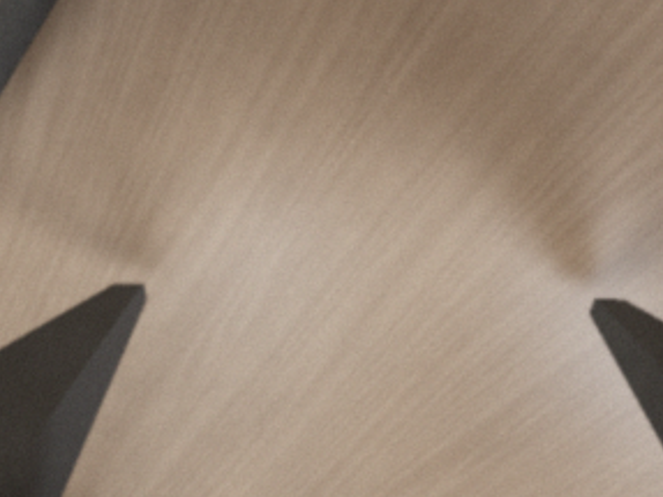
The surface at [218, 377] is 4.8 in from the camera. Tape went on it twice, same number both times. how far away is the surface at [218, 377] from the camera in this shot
The camera sees the surface at [218, 377] at a depth of 4.8 in.
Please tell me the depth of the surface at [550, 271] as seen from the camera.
Along the camera's viewing axis, the surface at [550, 271] is 3.9 in out.
